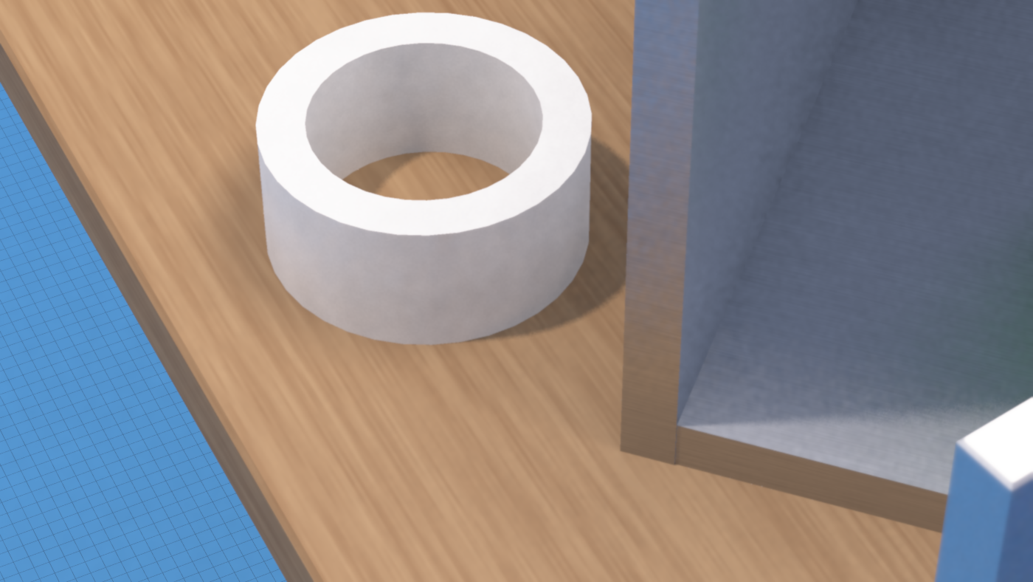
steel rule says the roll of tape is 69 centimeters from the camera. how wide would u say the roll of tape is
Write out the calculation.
Depth ≈ 69.0 cm (from the question)
Opposite edges: (260, 175), (590, 182)
Apparent span = √((590 - 260)² + (182 - 175)²) = 330 px
Focal length ≈ 2880 px
True span = depth · apparent span / focal length = 69.0 · 330 / 2880 = 7.9 cm
